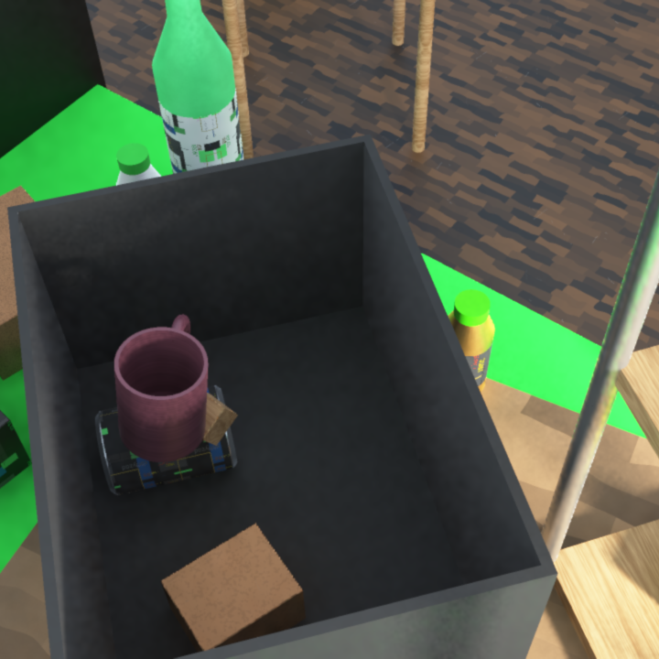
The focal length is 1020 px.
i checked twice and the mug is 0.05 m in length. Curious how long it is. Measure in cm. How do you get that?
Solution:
Actual size ~ 5.0 cm (from the question)
Answer: 5.0 cm
